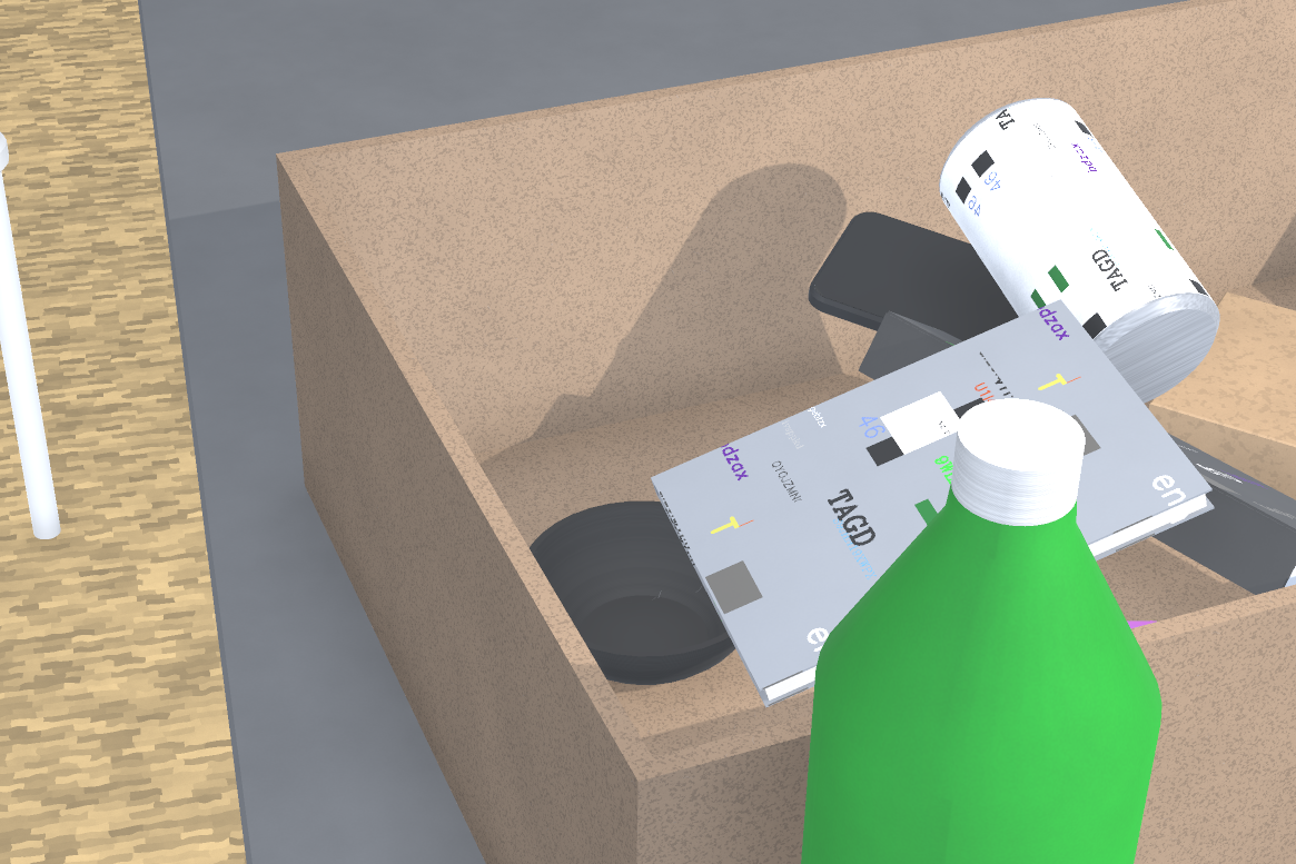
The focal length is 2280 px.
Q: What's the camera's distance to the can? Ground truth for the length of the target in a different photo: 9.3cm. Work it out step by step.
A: True size ≈ 13.4 cm
Endpoints: (979, 120), (1172, 386)
Size in the image = √((1172 − 979)² + (386 − 120)²) = 329 px
Distance from the camera = focal length × true size ÷ size in the image = 2280 × 13.4 ÷ 329 = 92.9 cm
